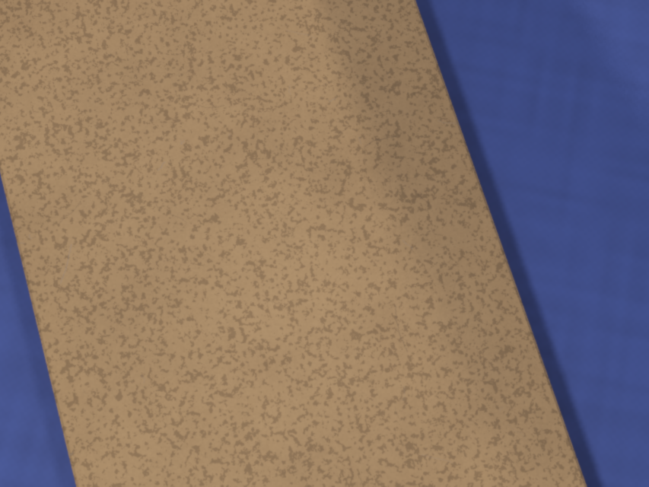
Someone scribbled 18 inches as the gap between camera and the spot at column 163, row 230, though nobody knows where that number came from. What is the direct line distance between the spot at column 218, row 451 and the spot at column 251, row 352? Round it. around 1 inch
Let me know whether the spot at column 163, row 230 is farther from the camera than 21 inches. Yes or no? no
